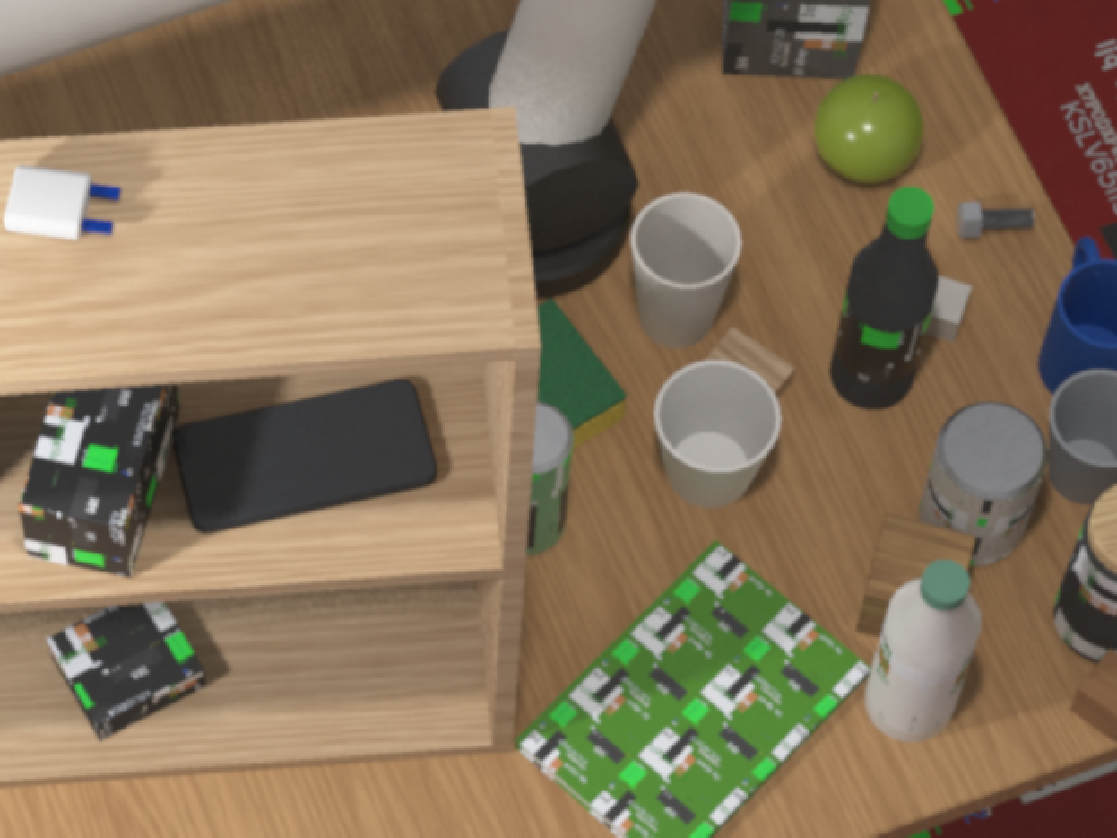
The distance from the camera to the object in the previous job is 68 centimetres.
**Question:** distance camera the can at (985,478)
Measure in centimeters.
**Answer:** The can at (985,478) has a depth from the camera of 251 centimetres.

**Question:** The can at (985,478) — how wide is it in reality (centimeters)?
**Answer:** The true width of the can at (985,478) is 7 centimetres.

